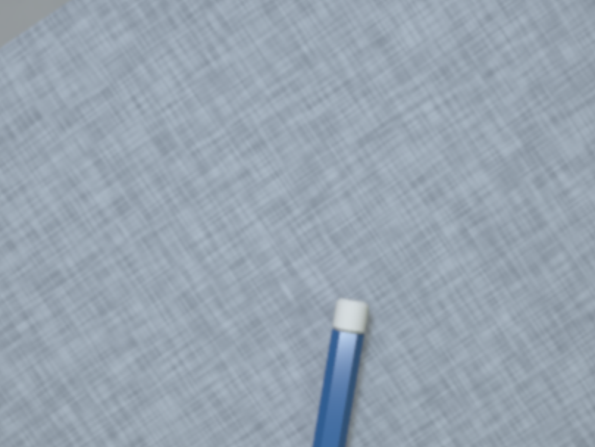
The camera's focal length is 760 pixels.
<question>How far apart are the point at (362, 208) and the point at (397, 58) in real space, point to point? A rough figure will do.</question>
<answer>The distance is about 5 cm.</answer>
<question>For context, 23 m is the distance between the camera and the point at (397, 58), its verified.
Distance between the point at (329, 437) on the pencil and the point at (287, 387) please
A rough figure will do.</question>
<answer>approx 2 cm</answer>
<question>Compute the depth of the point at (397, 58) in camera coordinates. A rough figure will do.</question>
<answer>About 23 cm, going by the photo. Is 23 m a typo?</answer>
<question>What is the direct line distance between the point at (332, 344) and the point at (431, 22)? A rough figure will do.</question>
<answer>Estimated: 10 cm.</answer>
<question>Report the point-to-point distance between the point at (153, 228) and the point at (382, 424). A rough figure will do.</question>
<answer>Around 9 cm.</answer>
